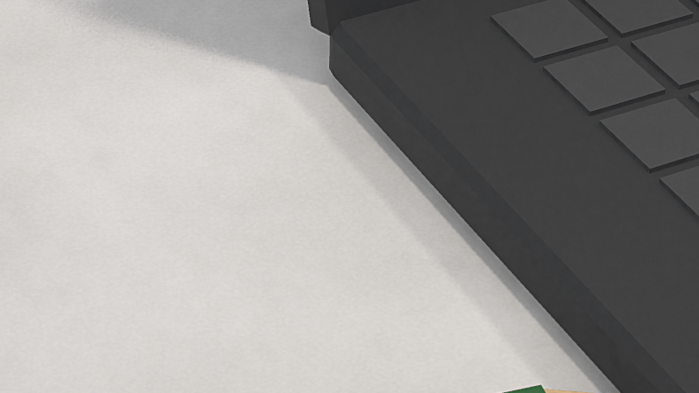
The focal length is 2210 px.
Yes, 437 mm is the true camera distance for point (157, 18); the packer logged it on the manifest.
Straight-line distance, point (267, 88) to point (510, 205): 68 mm.
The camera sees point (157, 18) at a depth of 437 mm.
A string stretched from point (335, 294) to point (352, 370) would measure 19 mm.
